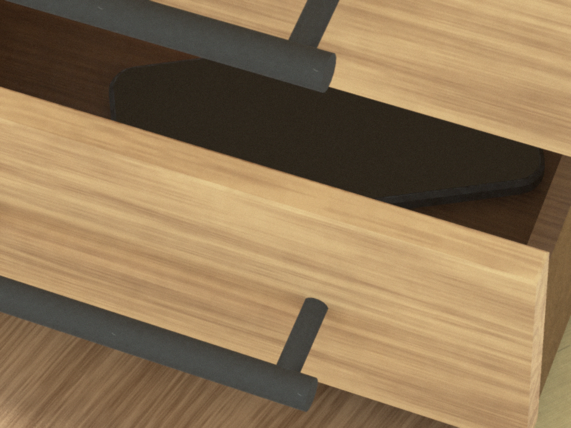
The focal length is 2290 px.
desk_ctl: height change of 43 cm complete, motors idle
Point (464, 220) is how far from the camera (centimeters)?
79 cm
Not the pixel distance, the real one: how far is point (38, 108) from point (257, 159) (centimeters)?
12.3 cm
